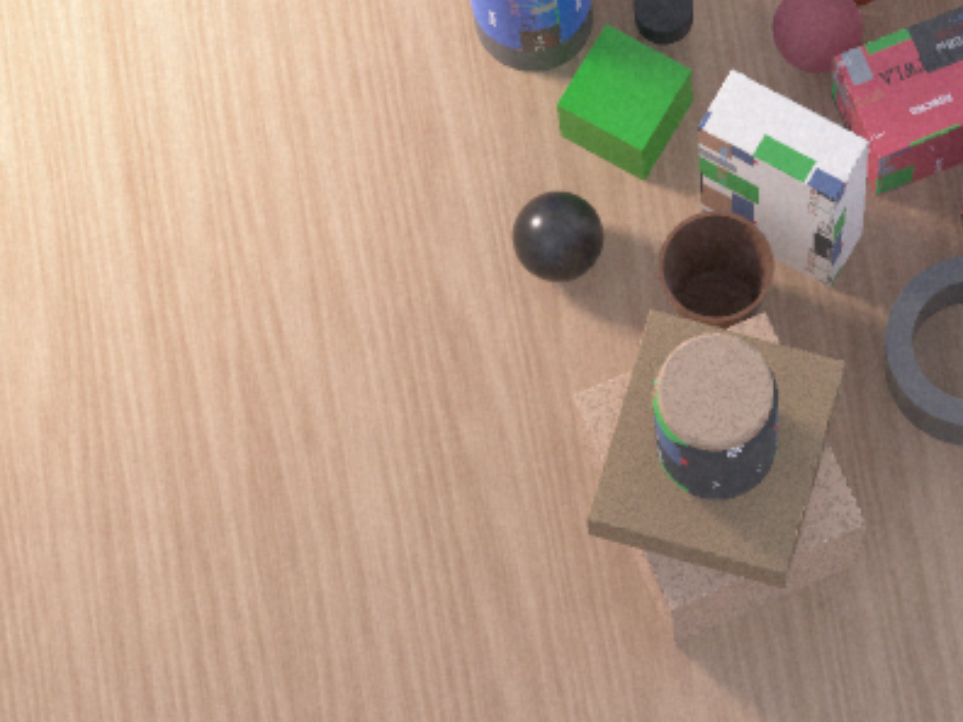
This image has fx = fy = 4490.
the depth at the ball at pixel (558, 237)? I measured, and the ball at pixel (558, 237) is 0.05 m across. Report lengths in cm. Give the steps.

Actual size = 5.0 cm (as stated)
Edge pixels: (514, 235), (601, 235)
Apparent size = 601 - 514 = 87 px
Depth = focal length * actual size / apparent size = 4490 * 5.0 / 87 = 258.0 cm
